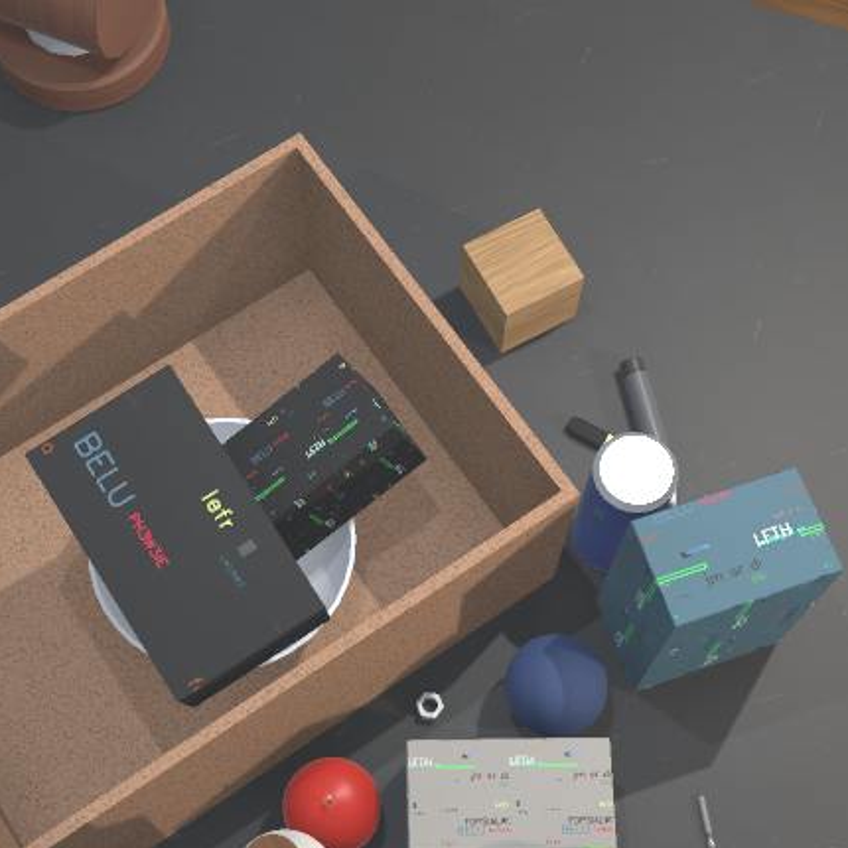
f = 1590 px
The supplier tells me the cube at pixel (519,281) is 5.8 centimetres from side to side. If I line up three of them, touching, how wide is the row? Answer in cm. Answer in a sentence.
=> It works out to 17.4 centimetres.
